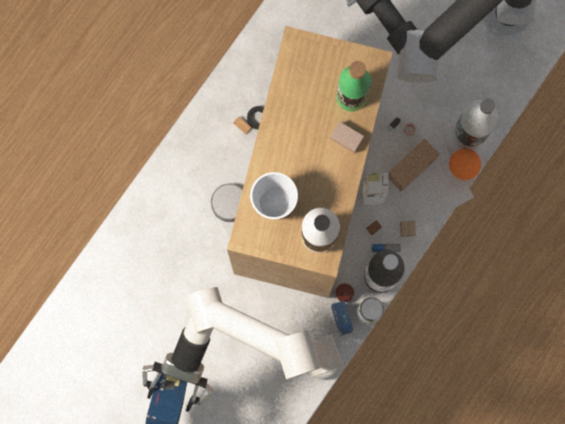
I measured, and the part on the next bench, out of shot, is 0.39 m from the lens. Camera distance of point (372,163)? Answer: Seen from the camera, point (372,163) lies at a depth of 3.41 m.
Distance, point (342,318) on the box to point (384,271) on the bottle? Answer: Between point (342,318) on the box and point (384,271) on the bottle, the distance is 0.19 m.
